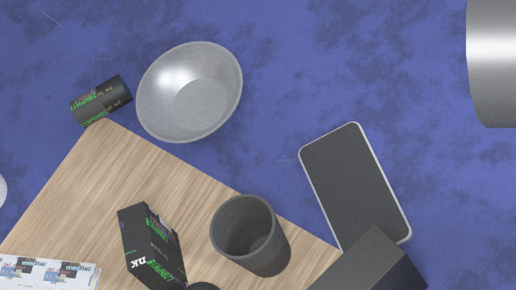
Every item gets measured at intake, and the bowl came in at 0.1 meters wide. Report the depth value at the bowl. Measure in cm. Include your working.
Actual size = 10.0 cm (your figure)
Edges: (149, 133), (230, 52)
Size in pixels = sqrt((230 - 149)^2 + (133 - 52)^2) = 115 px
Focal length: about 1350 px
Depth = focal length * actual size / size in pixels = 1350 * 10.0 / 115 = 117.4 cm
